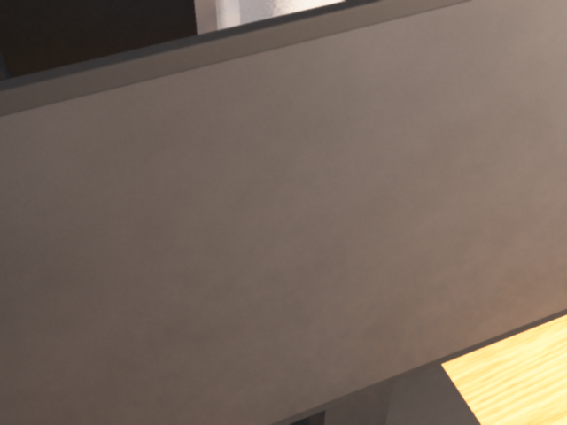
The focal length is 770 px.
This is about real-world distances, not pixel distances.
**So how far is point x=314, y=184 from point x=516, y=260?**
190 millimetres

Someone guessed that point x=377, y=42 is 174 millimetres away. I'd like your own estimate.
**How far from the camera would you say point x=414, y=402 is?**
647 millimetres

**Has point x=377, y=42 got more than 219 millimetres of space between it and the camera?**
yes

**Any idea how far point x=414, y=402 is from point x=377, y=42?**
411 millimetres

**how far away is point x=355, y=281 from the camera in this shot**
428 millimetres

